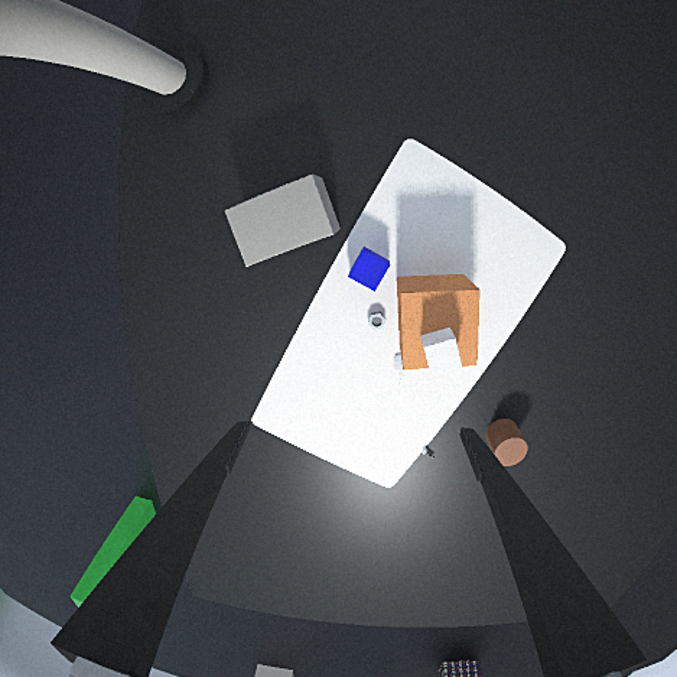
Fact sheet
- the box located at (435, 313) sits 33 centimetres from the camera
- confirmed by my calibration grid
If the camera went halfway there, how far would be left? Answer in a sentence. Going by the figure you gave, it's 16.5 centimetres.
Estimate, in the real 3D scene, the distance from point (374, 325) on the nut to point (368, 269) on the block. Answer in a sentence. From point (374, 325) on the nut to point (368, 269) on the block it is 6.9 centimetres.
